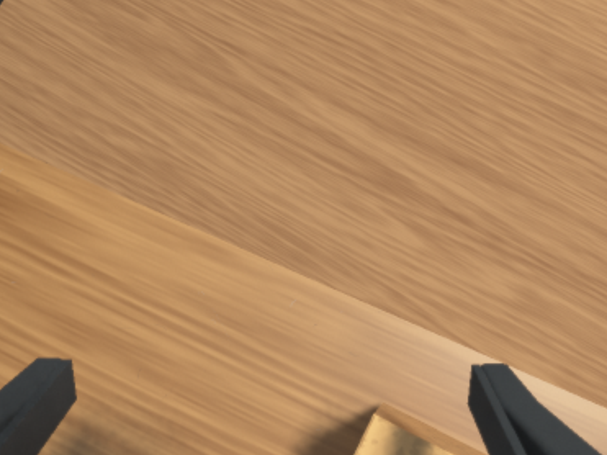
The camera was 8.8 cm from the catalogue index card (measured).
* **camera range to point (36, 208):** 32.1 cm.
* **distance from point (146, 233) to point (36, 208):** 5.9 cm.
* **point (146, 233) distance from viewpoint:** 30.9 cm.
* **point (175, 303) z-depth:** 29.9 cm.
